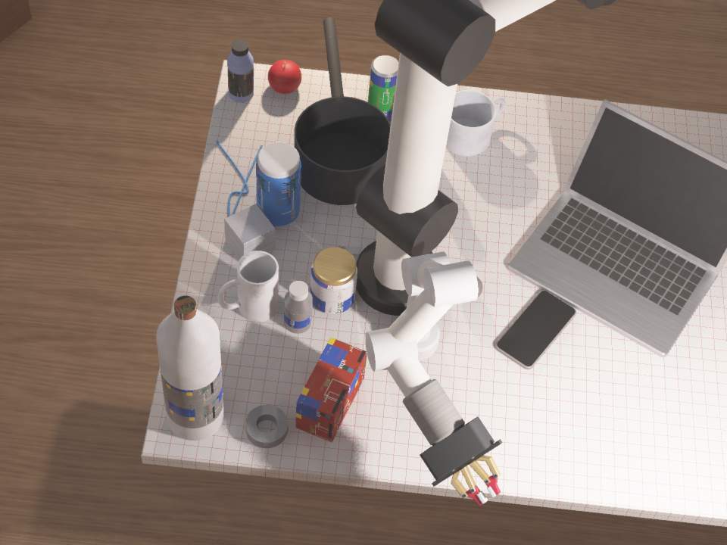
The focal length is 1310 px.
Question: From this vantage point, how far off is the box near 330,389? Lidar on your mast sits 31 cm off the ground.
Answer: around 198 cm

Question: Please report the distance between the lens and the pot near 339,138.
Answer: around 236 cm

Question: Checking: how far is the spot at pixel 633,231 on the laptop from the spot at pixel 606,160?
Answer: around 13 cm

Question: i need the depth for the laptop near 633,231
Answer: around 227 cm

